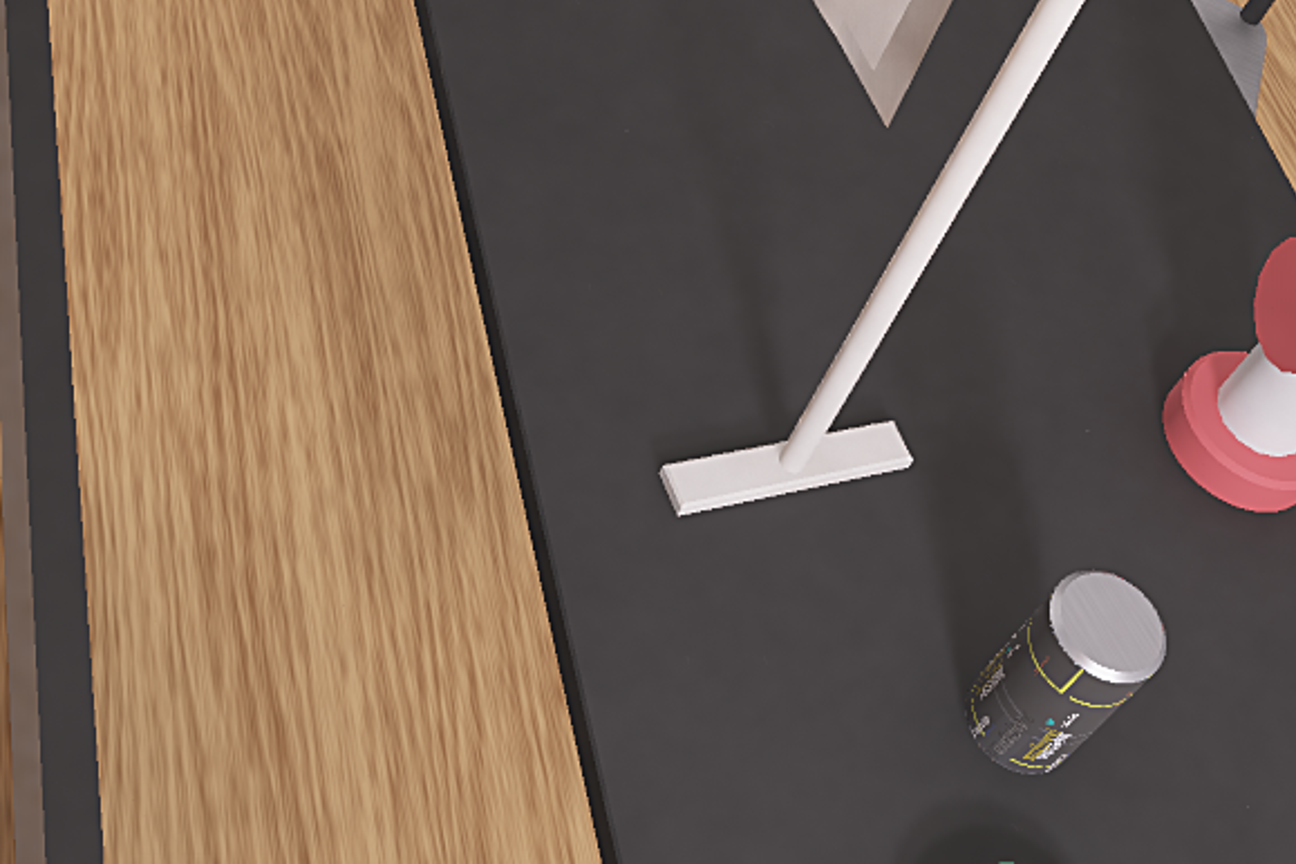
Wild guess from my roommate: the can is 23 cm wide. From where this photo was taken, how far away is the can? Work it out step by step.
Real size ~ 6.2 cm
Edge pixels: (1022, 630), (1107, 715)
Size in the image = sqrt((1107 - 1022)**2 + (715 - 630)**2) = 120 px
Focal length ~ 1830 px
Depth = focal length * real size / size in the image = 1830 * 6.2 / 120 = 94.5 cm
